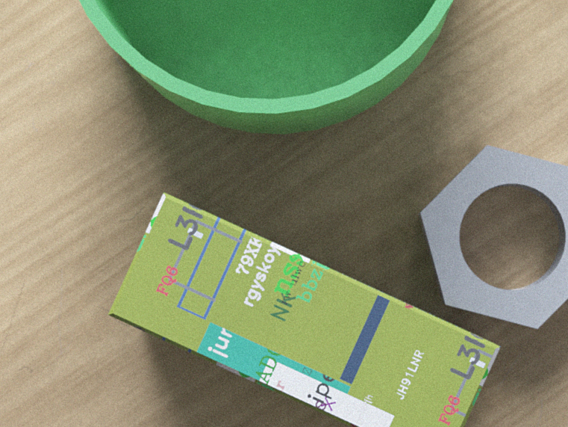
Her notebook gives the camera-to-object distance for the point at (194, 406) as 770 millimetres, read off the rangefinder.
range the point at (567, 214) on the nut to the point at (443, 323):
84 millimetres
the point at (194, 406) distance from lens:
770 millimetres
